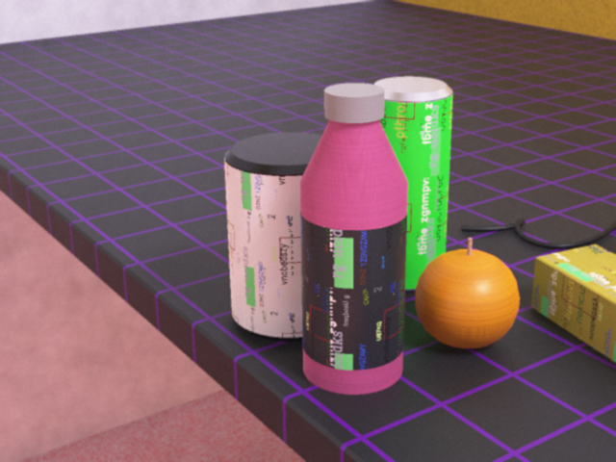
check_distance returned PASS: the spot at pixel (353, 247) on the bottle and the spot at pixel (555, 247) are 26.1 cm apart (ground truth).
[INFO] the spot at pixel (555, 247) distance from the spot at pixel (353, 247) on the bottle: 26.1 cm
